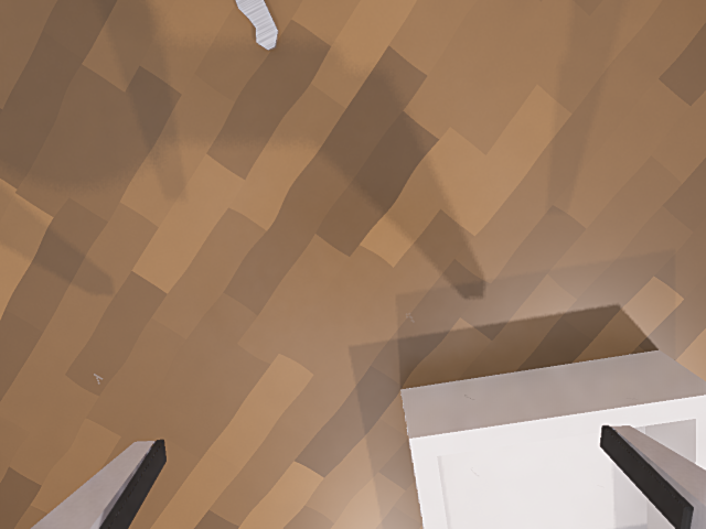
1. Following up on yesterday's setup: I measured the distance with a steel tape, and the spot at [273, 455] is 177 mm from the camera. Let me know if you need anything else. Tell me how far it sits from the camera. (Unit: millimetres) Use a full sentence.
The scene depth at the spot at [273, 455] is 177 mm.
